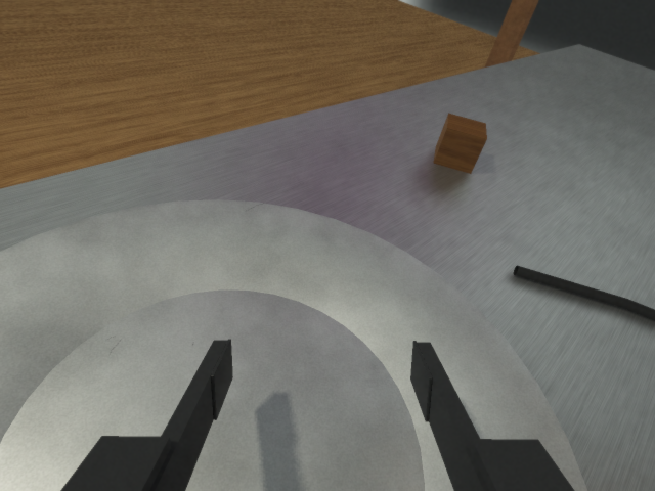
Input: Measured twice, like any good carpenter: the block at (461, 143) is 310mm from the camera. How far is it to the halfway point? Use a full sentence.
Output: That comes to 155mm.
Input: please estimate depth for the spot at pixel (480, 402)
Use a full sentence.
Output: The spot at pixel (480, 402) sits 159mm from the camera.
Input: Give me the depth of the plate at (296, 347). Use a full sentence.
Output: Measured from the camera, the plate at (296, 347) is 173mm away.
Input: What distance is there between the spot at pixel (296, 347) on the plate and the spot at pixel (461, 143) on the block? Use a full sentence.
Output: Between the spot at pixel (296, 347) on the plate and the spot at pixel (461, 143) on the block, the distance is 214mm.
